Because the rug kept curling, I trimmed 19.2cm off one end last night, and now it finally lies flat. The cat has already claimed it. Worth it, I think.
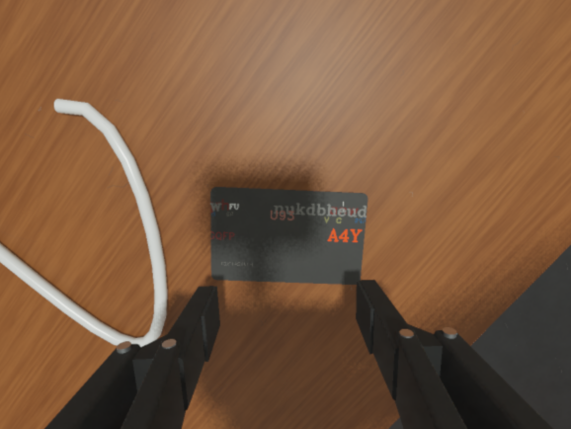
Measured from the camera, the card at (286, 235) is 18.8cm away.
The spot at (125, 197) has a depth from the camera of 18.4cm.
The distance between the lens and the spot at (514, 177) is 18cm.
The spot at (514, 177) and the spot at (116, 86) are 21.6cm apart.
